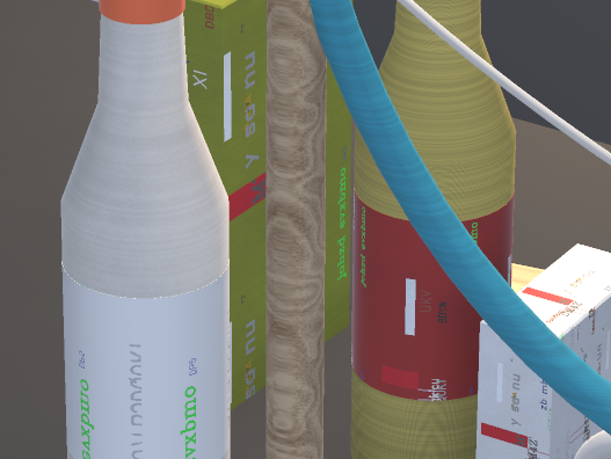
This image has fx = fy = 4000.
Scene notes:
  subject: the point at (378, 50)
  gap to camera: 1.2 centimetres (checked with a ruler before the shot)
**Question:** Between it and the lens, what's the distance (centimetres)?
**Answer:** About 221 centimetres, going by the photo. Is 1.2 centimetres a typo?

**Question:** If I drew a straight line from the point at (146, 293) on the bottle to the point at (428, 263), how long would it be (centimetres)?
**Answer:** About 12 centimetres

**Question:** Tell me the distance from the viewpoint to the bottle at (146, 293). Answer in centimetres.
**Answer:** About 142 centimetres

